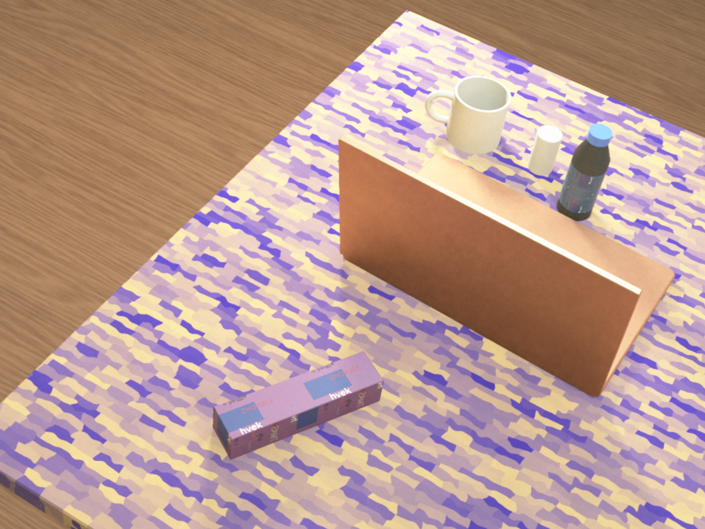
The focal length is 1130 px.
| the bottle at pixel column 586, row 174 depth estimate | 144.9 cm. |
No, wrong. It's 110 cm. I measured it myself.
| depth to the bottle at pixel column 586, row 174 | 110 cm. |
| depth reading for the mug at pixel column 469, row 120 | 117 cm. |
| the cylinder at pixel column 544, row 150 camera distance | 116.1 cm. |
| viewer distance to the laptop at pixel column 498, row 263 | 92.7 cm. |
